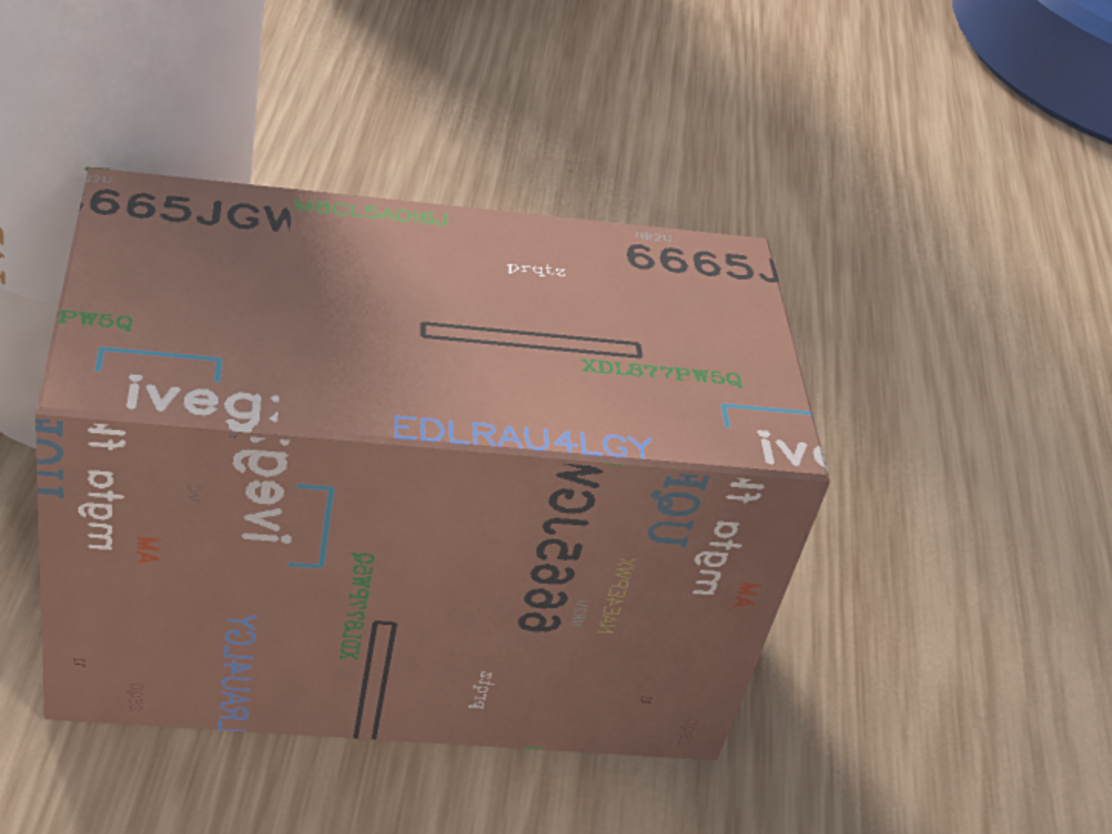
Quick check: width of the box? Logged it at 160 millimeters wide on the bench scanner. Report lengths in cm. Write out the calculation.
Real size = 16.0 cm, as given
Answer: 16.0 cm
